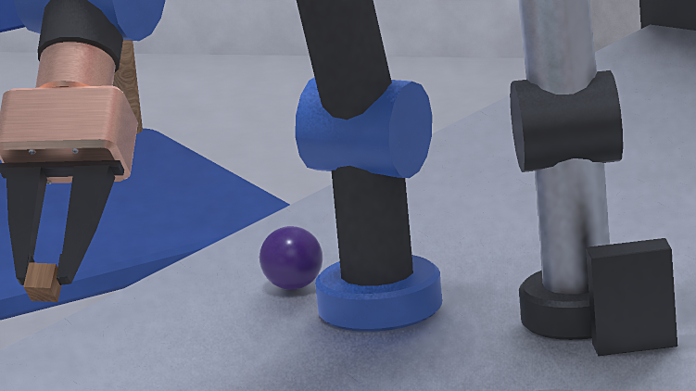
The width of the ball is 0.06 m.
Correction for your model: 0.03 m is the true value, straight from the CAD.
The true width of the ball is 0.03 m.
